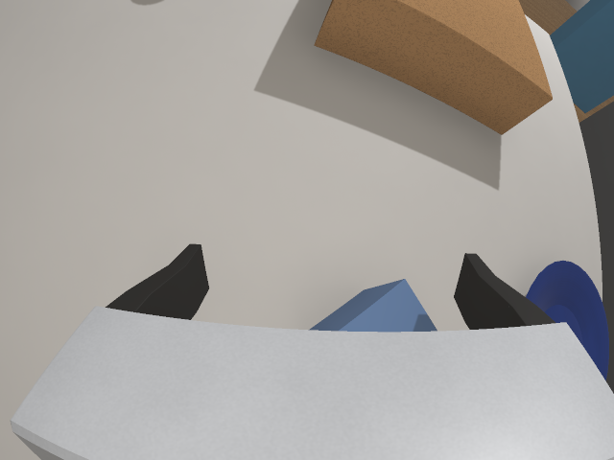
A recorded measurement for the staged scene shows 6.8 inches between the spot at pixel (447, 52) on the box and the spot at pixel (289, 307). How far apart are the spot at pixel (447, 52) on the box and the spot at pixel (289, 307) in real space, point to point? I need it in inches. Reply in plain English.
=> As the crow flies, the spot at pixel (447, 52) on the box to the spot at pixel (289, 307) is 6.8 inches.
